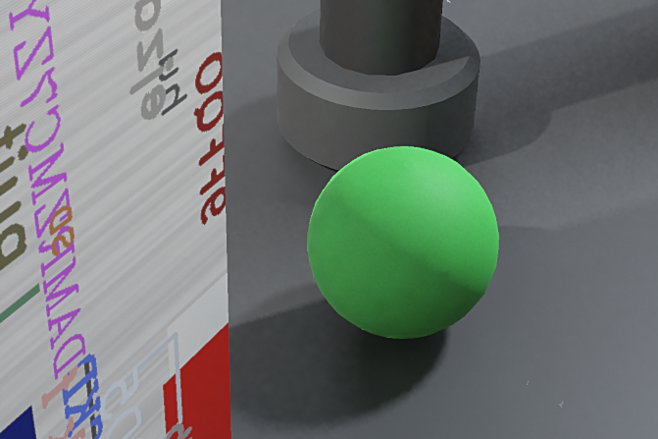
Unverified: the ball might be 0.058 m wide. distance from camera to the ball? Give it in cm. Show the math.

Actual size ~ 5.5 cm
Edge pixels: (318, 284), (488, 199)
Size in pixels = sqrt((488 - 318)**2 + (284 - 199)**2) = 190 px
Focal length ~ 1420 px
Depth = focal length * actual size / size in pixels = 1420 * 5.5 / 190 = 41.1 cm
